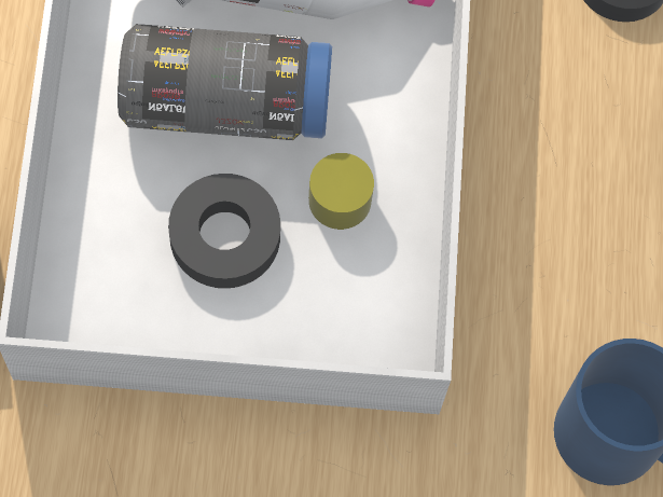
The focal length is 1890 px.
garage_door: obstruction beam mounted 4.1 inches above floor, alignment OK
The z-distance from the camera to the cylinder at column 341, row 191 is 45.8 inches.
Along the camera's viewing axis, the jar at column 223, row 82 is 45.3 inches out.
